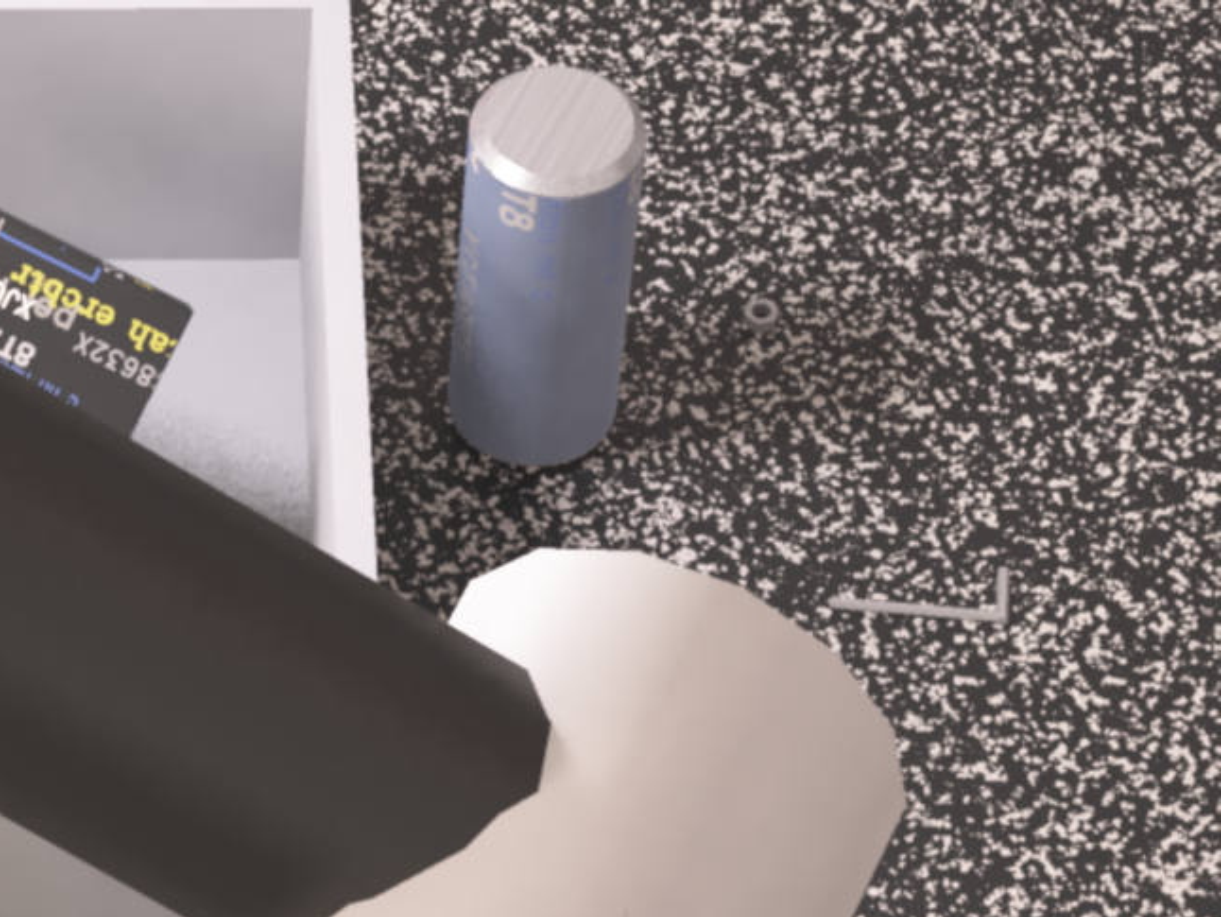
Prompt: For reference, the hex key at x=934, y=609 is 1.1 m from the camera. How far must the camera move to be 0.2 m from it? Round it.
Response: 0.9 m

